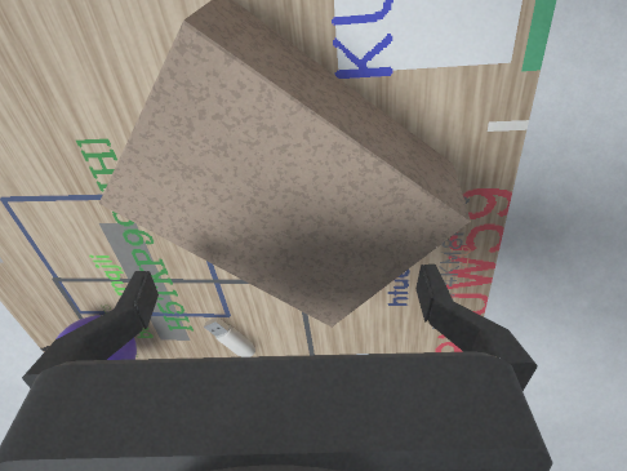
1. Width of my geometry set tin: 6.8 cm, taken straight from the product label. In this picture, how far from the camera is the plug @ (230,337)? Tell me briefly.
The camera is 28 cm from the plug @ (230,337).
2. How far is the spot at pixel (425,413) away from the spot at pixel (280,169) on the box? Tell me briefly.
9 cm or so.
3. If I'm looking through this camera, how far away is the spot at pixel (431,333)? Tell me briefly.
I'd say 27 cm.
